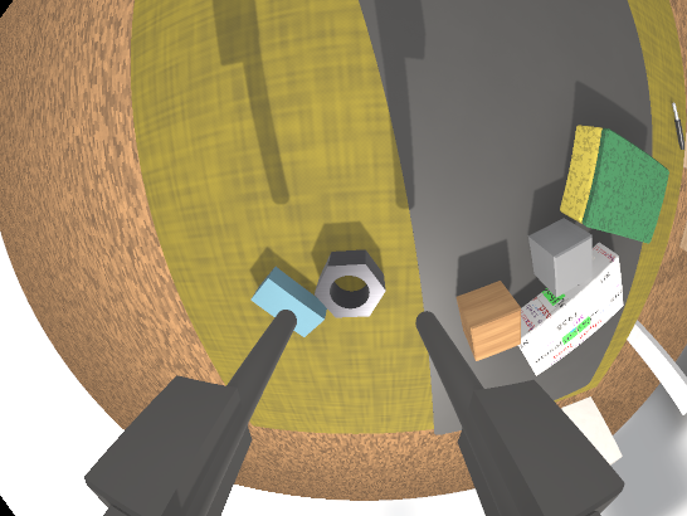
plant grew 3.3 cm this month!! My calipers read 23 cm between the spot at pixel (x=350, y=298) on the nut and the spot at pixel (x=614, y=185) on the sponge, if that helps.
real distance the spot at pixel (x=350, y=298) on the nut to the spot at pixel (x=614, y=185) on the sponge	23 cm
